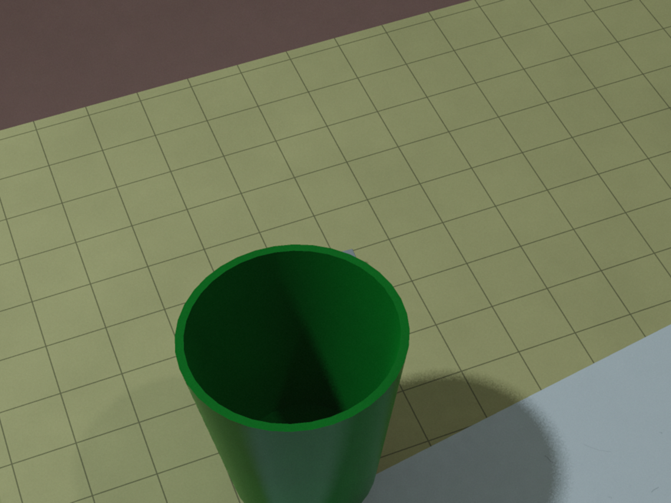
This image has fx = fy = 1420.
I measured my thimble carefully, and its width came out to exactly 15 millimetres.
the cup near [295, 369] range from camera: 540 millimetres
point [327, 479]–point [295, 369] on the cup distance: 63 millimetres
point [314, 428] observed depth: 452 millimetres
